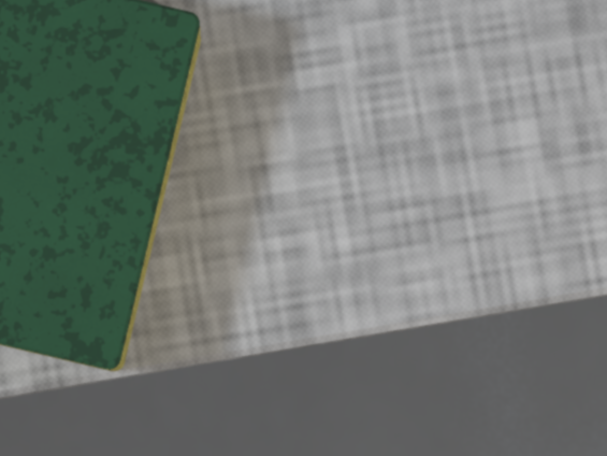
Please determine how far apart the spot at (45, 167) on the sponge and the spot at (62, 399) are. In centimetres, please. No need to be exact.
96 centimetres.
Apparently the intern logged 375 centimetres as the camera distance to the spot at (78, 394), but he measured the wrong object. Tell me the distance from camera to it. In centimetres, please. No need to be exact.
175 centimetres.
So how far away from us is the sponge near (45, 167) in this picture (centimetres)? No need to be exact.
80 centimetres.
